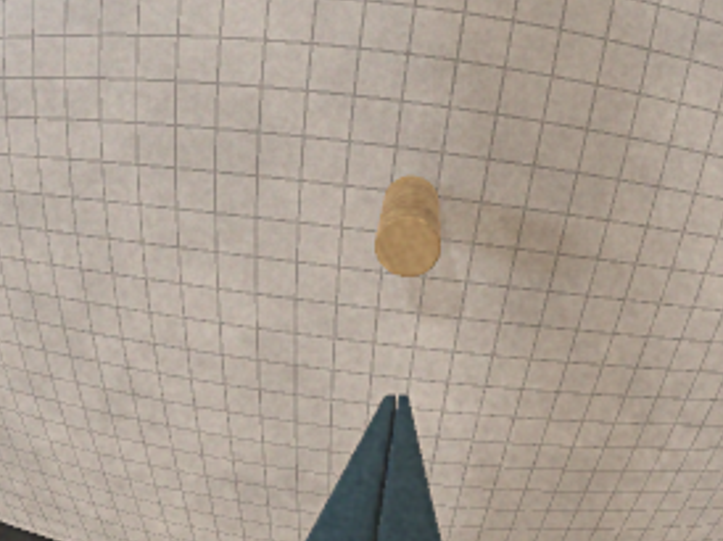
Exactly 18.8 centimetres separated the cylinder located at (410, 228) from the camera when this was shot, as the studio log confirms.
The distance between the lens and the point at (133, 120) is 22.8 centimetres.
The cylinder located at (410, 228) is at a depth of 18.8 centimetres.
